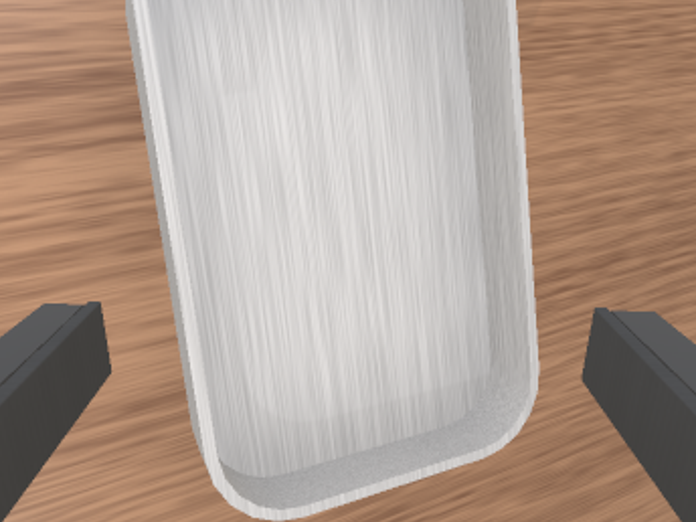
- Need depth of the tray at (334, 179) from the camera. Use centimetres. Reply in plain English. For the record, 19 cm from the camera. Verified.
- The depth at the tray at (334, 179) is 19 cm.
